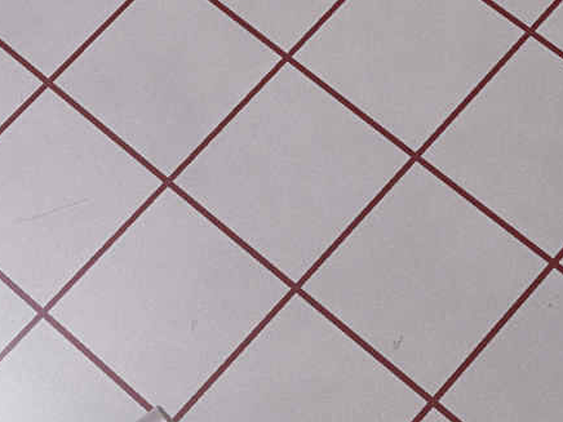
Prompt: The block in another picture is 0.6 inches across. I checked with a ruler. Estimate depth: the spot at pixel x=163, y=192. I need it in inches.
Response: 18.1

